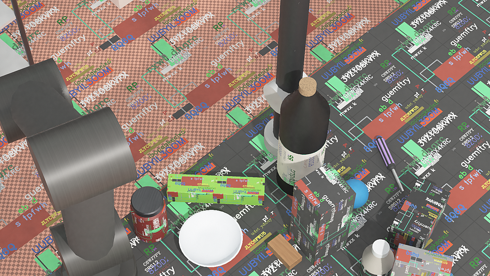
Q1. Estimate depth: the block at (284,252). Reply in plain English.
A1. About 1.87 meters.

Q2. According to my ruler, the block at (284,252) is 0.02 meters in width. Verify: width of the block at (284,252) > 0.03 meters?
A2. no

